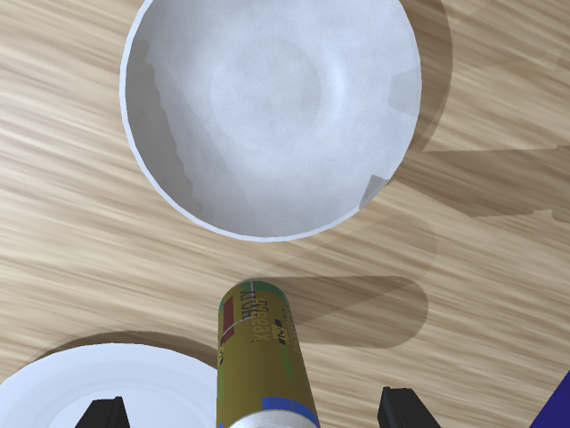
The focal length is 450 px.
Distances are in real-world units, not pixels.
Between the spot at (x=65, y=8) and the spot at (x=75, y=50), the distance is 2.3cm.
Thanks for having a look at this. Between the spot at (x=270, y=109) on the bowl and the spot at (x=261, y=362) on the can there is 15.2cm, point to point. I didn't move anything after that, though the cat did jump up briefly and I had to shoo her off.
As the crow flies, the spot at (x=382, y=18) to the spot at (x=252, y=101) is 8.8cm.
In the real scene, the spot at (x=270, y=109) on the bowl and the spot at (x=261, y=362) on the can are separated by 15.2cm, point to point.
